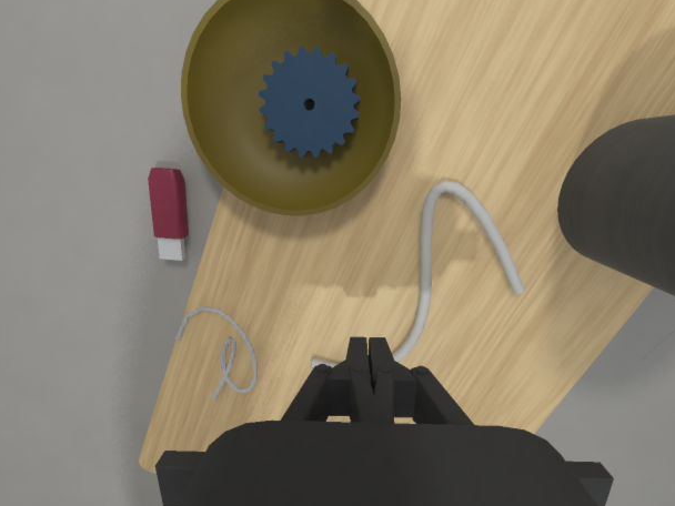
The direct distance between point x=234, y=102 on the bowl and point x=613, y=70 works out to 202mm.
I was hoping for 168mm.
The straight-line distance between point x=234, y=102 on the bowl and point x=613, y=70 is 202mm.
